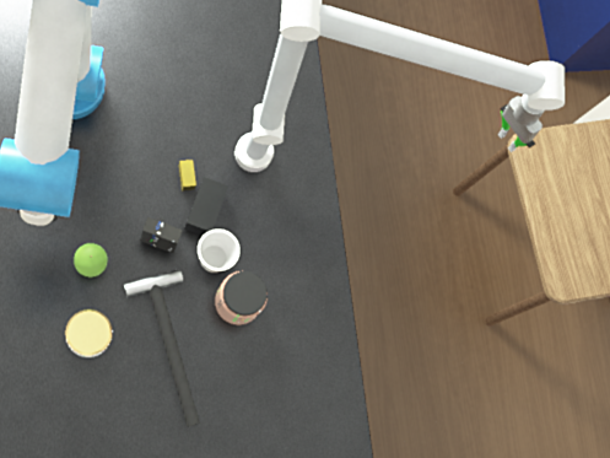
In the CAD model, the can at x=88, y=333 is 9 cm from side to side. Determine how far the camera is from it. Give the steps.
Actual size: about 9.0 cm (given)
Edges: (66, 333), (111, 333)
Size in pixels = 111 - 66 = 45 px
Focal length: about 1110 px
Depth = focal length * actual size / size in pixels = 1110 * 9.0 / 45 = 222.0 cm
